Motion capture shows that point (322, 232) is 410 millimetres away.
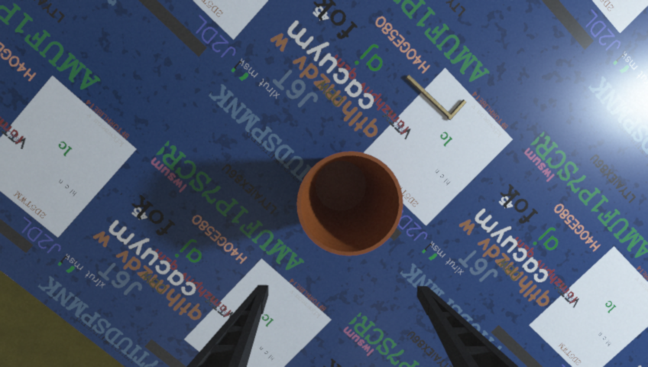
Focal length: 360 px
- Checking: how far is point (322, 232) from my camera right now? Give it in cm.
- 41 cm
